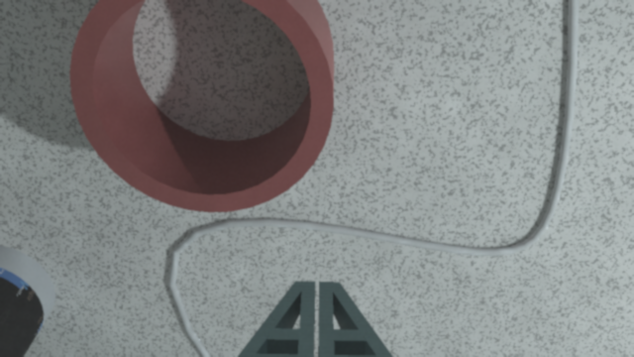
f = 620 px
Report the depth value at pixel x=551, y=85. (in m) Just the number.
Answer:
0.259
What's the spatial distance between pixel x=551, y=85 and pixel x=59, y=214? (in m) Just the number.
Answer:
0.232
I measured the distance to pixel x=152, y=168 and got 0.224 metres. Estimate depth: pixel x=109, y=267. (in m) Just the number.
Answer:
0.296
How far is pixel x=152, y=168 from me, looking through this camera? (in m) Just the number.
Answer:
0.224
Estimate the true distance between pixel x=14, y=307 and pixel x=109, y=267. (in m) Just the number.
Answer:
0.044
